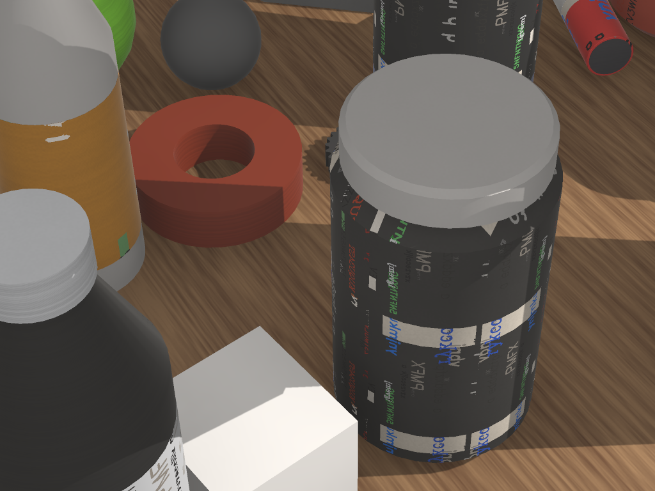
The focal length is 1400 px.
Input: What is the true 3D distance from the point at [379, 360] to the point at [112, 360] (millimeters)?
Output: 124
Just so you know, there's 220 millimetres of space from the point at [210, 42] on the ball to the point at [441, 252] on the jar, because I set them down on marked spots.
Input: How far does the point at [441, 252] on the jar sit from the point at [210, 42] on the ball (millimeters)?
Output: 220
